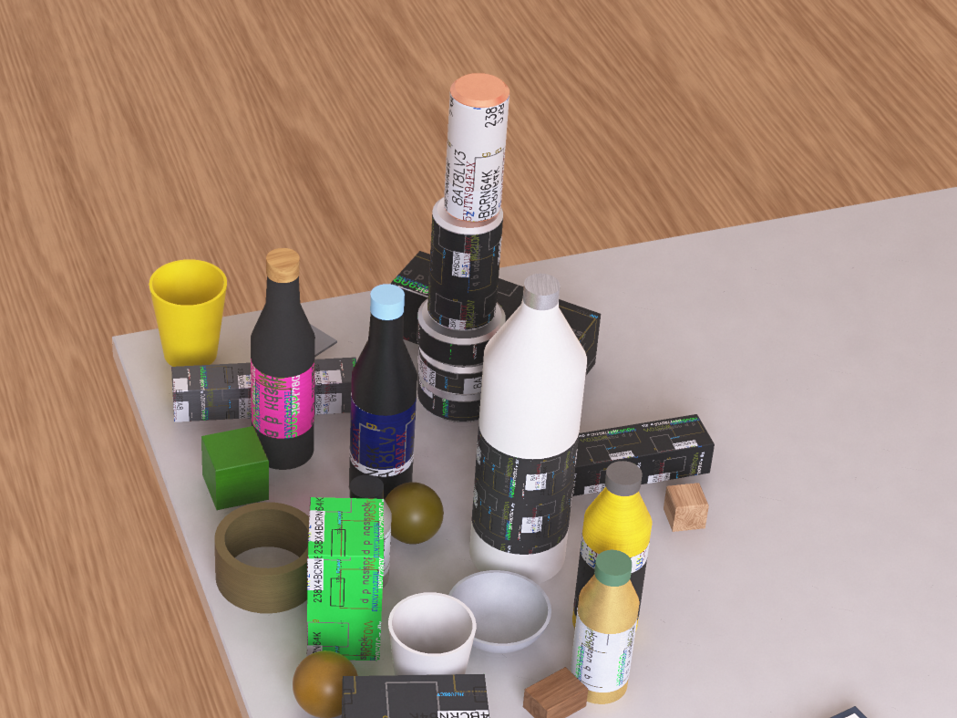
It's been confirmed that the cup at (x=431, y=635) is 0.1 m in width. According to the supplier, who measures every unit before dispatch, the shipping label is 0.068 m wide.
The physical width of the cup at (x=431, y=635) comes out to 0.1 m.
